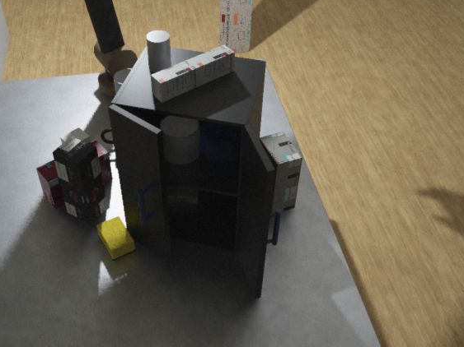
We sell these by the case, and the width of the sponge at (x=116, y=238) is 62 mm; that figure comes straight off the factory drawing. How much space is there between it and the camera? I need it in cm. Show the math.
Real span = 6.2 cm (as stated)
Edges: (104, 244), (128, 232)
Span in the image = sqrt((128 - 104)^2 + (244 - 232)^2) = 27 px
Focal length ≈ 560 px
Depth = focal length * real span / span in the image = 560 * 6.2 / 27 = 128.6 cm
